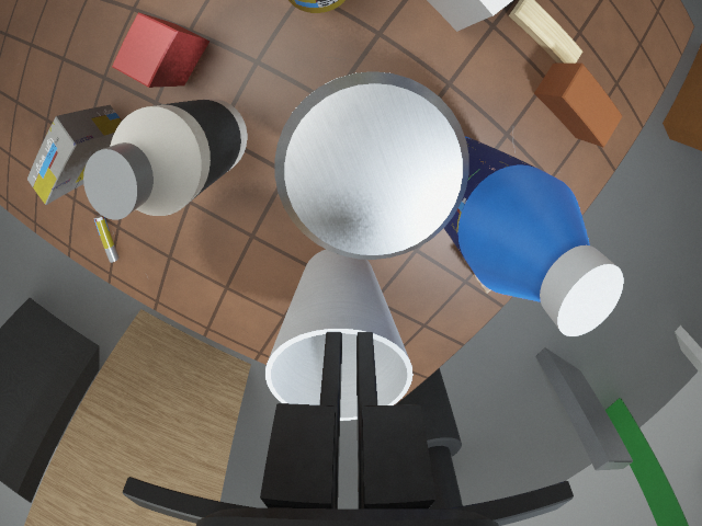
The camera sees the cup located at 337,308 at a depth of 0.16 m.
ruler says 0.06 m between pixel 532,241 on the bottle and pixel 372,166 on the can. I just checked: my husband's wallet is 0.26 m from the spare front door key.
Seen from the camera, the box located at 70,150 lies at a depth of 0.13 m.
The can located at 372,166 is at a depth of 0.09 m.
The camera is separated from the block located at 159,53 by 0.12 m.
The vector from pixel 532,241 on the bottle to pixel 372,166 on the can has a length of 0.06 m.
